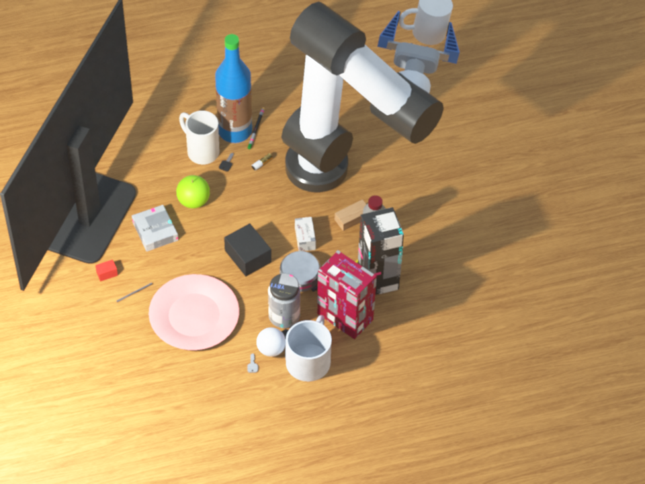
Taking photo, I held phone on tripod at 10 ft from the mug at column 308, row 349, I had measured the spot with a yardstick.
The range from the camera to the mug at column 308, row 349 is 10 ft.
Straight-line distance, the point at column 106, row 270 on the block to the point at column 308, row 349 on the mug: 1.2 ft.
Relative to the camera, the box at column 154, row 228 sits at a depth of 10.4 ft.
